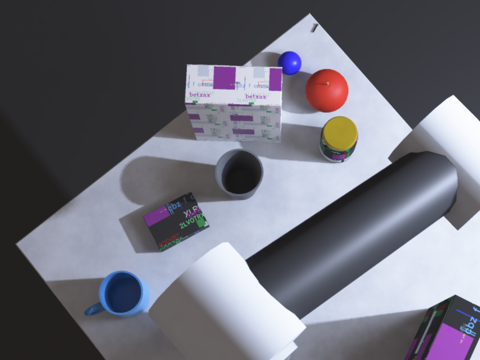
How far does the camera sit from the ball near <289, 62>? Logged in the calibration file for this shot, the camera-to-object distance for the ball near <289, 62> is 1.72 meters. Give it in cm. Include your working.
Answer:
Distance ~ 172.0 cm (your figure)
So the depth is 172.0 cm.
